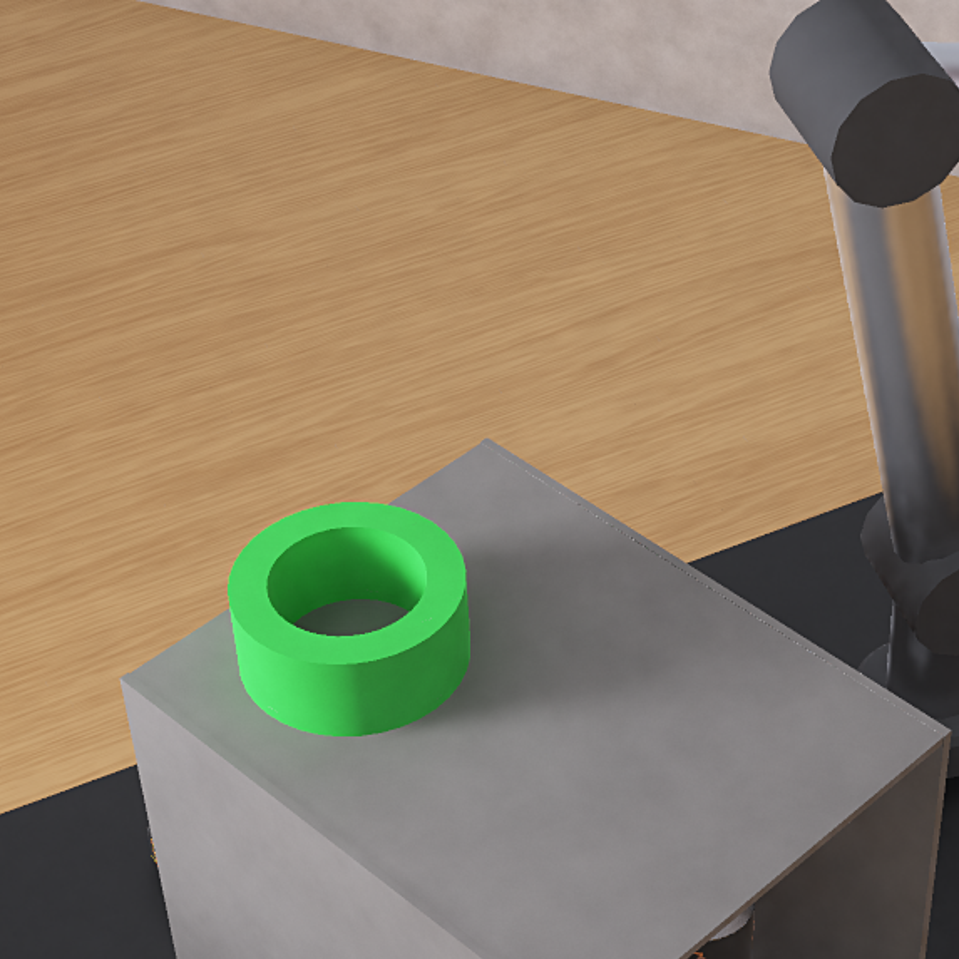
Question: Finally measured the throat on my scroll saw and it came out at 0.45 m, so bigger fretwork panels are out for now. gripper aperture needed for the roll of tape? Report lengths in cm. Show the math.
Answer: Distance from the camera ≈ 122.4 cm
Endpoints: (234, 637), (467, 601)
Size in pixels = √((467 − 234)² + (637 − 601)²) = 236 px
Focal length ≈ 2620 px
Real size = distance from the camera × size in pixels ÷ focal length = 122.4 × 236 ÷ 2620 = 11.0 cm
